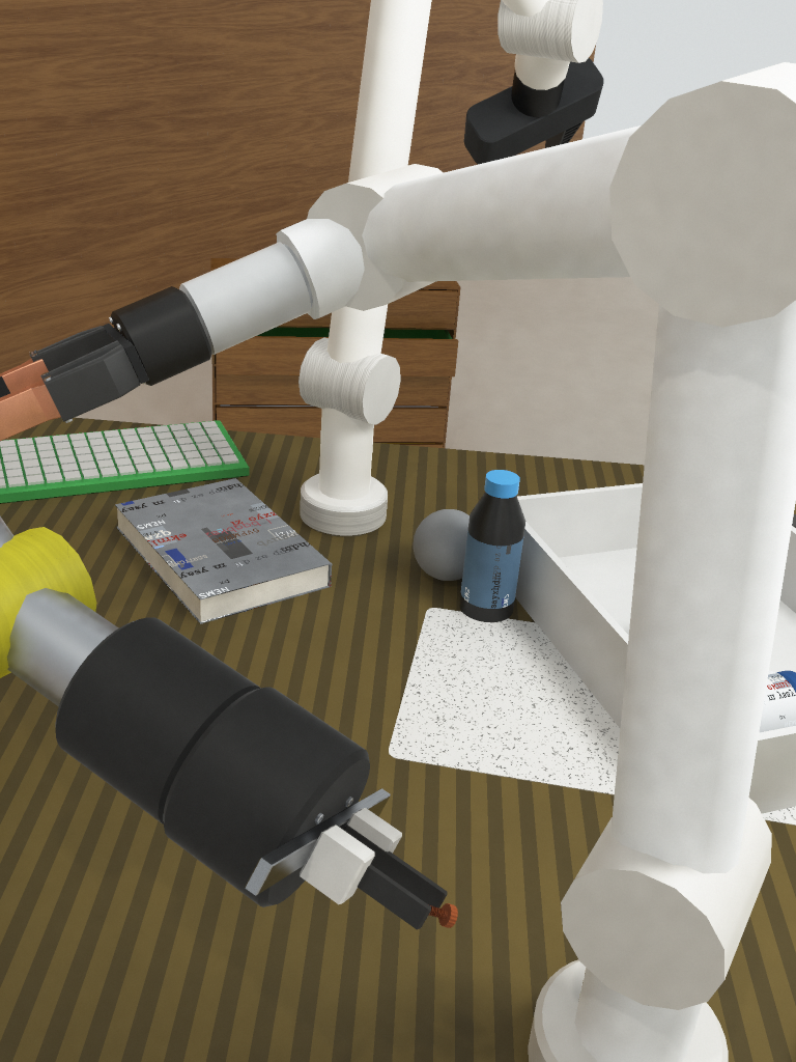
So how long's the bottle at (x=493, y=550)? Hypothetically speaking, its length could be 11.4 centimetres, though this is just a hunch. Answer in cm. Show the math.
Distance ≈ 101.2 cm
Endpoints: (484, 622), (503, 470)
Size in the image = √((503 − 484)² + (622 − 470)²) = 153 px
Focal length ≈ 1130 px
Physical size = distance × size in the image / focal length = 101.2 × 153 / 1130 = 13.7 cm
